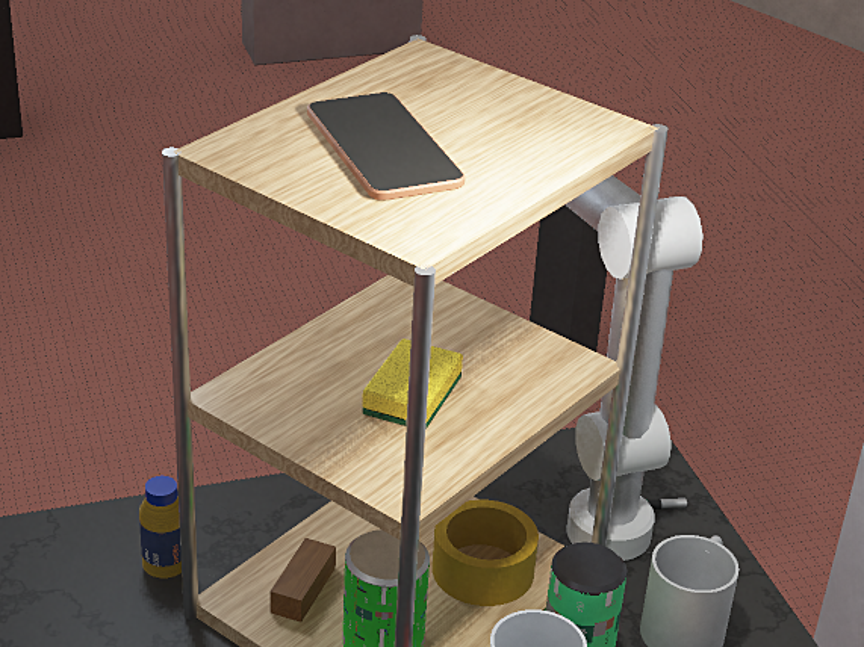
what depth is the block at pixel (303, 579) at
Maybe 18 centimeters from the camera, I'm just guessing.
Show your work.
Physical size: about 3.8 cm
Edges: (285, 568), (320, 590)
Size in the image = sqrt((320 - 285)^2 + (590 - 568)^2) = 41 px
Focal length: about 1640 px
Depth = focal length * physical size / size in the image = 1640 * 3.8 / 41 = 152.0 cm
